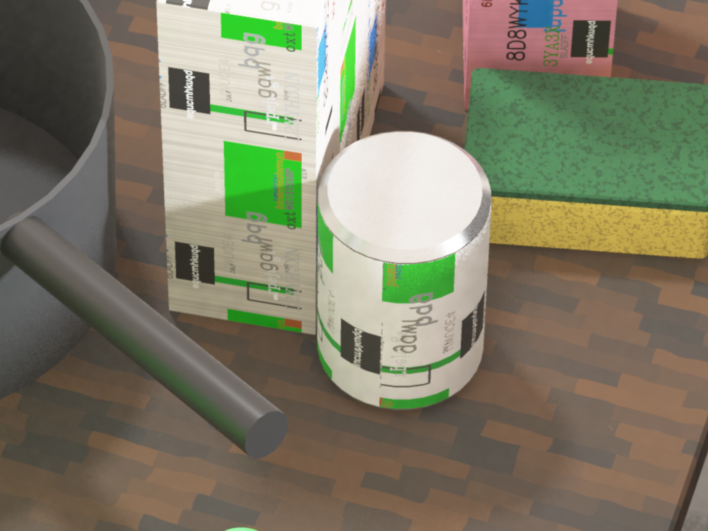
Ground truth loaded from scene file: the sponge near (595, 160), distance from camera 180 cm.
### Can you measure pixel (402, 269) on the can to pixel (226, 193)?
9 cm

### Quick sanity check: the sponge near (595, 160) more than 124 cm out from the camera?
yes

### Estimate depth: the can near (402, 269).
168 cm

